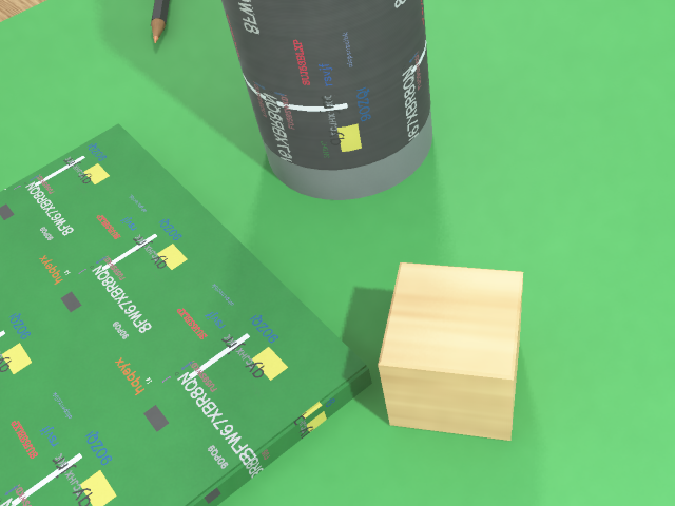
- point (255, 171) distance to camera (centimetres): 30
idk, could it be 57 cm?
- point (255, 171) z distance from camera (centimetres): 30
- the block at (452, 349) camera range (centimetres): 19
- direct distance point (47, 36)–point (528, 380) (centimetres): 29
